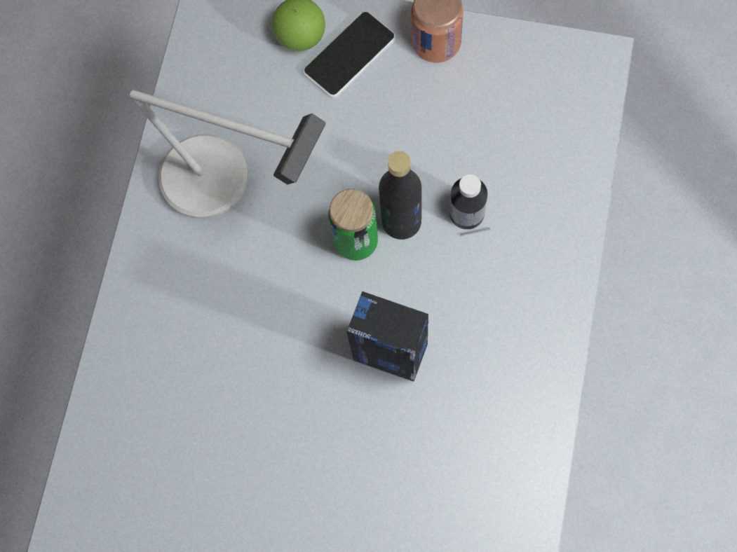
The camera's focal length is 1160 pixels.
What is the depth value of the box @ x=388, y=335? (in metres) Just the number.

1.5

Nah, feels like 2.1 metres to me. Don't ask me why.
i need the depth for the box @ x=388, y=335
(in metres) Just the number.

1.5

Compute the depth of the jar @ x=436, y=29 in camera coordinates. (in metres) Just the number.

1.7

